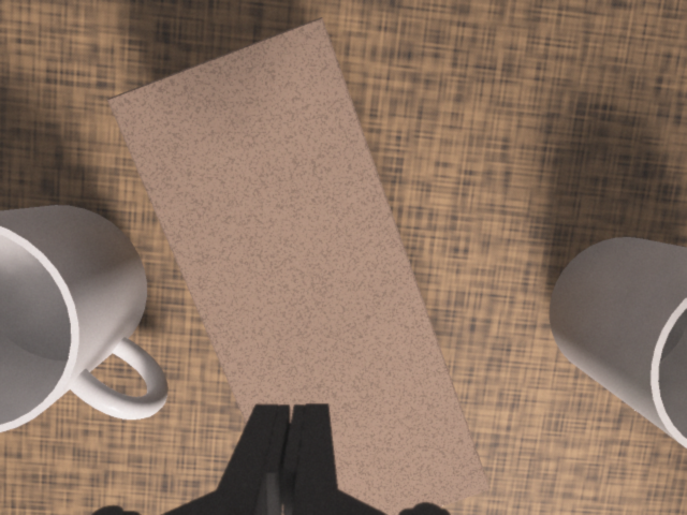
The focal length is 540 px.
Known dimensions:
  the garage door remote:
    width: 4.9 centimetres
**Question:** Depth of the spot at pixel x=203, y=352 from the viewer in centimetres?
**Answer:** 30.6 centimetres

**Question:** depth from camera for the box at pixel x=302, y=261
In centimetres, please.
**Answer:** 22.5 centimetres

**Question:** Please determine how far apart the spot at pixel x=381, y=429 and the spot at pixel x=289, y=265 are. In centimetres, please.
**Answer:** 8.3 centimetres

